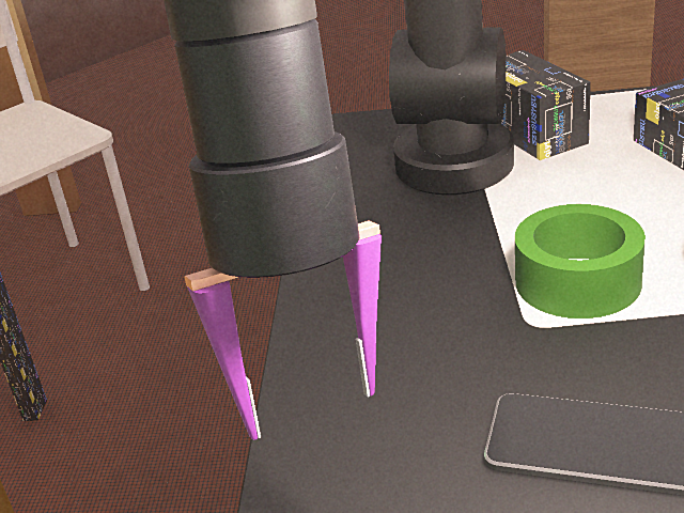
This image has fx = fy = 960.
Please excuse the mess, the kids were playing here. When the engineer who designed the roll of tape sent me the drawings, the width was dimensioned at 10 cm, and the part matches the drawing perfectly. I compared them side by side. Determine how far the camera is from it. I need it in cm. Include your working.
Physical span = 10.0 cm (given)
Endpoints: (515, 261), (642, 261)
Span in pixels = 642 - 515 = 127 px
Depth = focal length × physical span / span in pixels = 960 × 10.0 / 127 = 75.6 cm
